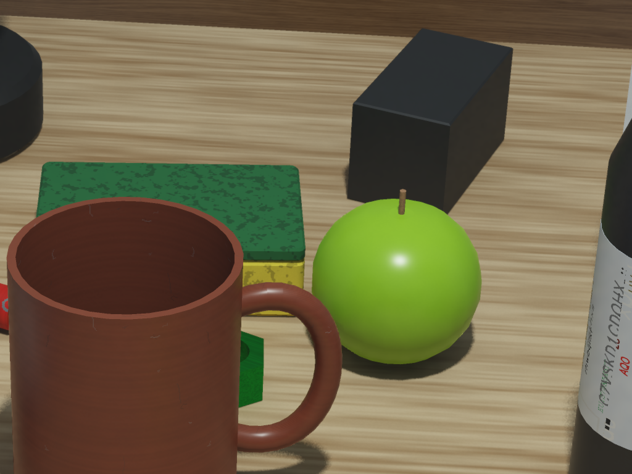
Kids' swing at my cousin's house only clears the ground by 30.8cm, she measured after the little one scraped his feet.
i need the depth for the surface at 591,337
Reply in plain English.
The z-distance from the camera to the surface at 591,337 is 76.4cm.
